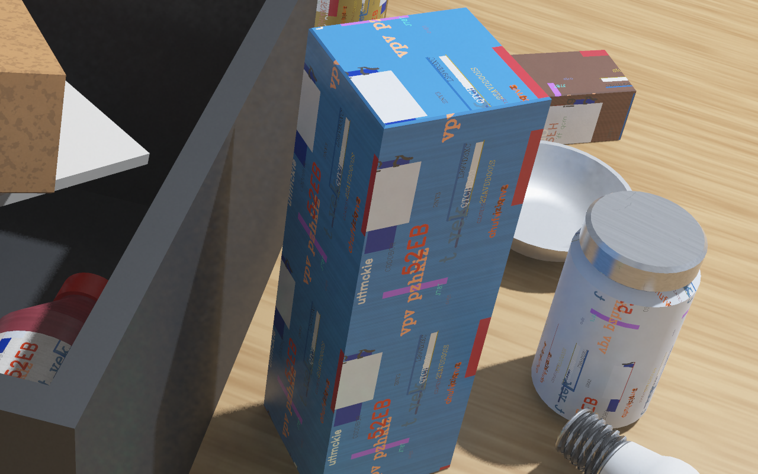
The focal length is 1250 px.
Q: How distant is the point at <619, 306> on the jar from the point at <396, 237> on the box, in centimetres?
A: Approx. 14.1 centimeters
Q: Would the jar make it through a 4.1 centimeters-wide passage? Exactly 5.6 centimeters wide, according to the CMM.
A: No
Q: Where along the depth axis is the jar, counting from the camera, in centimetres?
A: Approx. 52.5 centimeters
